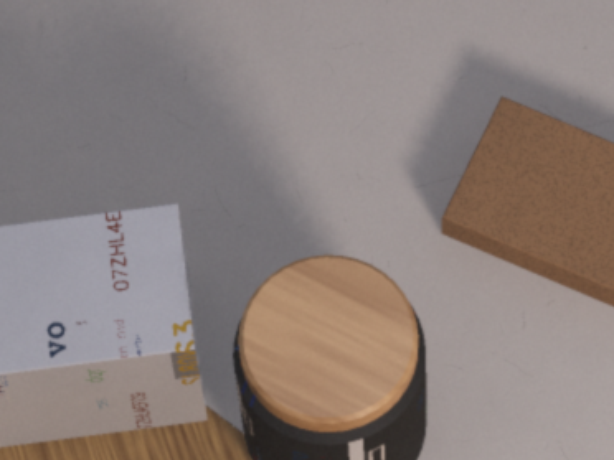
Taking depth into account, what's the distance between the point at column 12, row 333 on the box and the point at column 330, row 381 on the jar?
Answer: 0.5 ft
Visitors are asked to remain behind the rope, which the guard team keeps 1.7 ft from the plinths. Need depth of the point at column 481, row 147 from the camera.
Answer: 5.6 ft
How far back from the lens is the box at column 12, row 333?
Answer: 5.2 ft
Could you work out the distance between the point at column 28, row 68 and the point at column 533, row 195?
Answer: 0.8 ft
